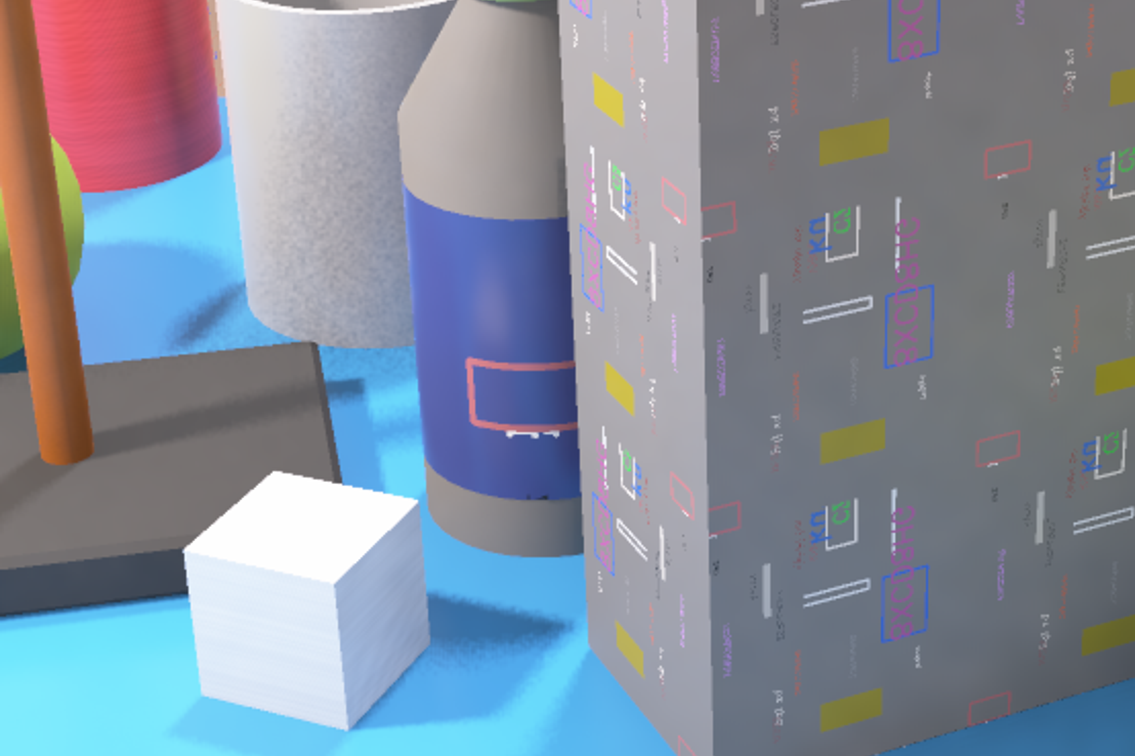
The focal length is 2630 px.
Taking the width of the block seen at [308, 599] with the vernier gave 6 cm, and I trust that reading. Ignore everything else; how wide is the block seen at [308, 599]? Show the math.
True size ≈ 6.0 cm (as stated)
Answer: 6.0 cm
